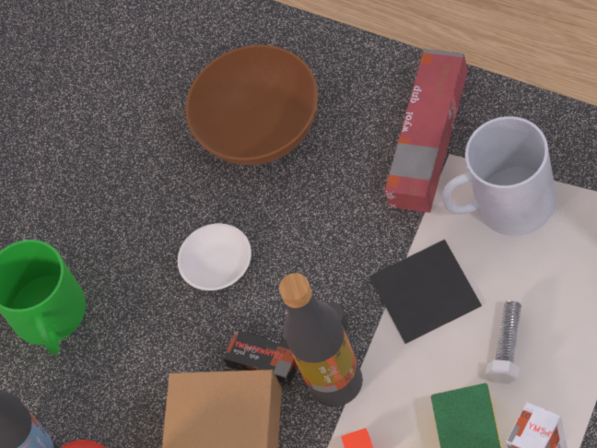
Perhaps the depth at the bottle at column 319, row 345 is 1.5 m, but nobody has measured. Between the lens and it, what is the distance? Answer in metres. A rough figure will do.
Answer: 2 m.
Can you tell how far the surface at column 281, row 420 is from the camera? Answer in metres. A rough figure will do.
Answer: 2.2 m.
